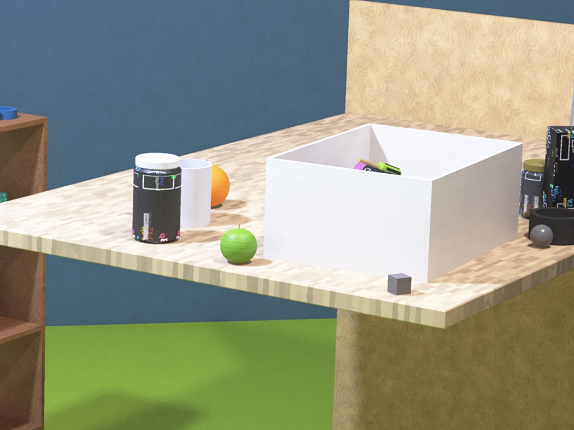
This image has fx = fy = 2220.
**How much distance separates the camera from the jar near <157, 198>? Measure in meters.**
3.75

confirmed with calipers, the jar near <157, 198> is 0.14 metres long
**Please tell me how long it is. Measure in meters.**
0.14

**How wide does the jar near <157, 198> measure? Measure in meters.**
0.07

